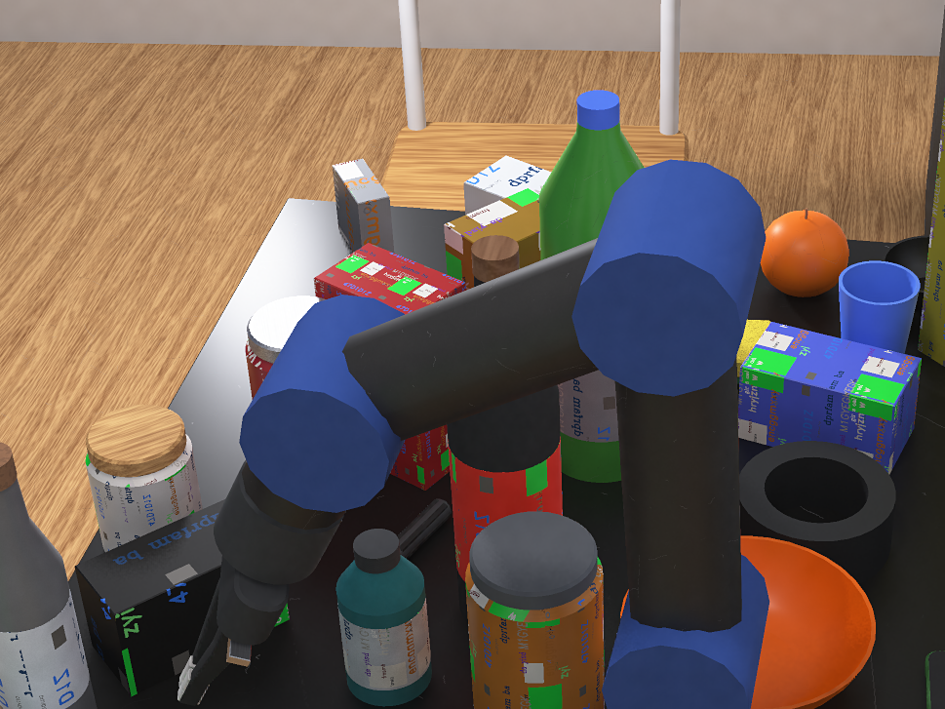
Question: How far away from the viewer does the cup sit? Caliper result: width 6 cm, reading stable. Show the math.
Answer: Physical size ~ 6.0 cm (given)
Edges: (839, 294), (913, 311)
Apparent size = sqrt((913 - 839)**2 + (311 - 294)**2) = 76 px
Focal length ~ 1880 px
Distance from the camera = focal length * physical size / apparent size = 1880 * 6.0 / 76 = 148.4 cm
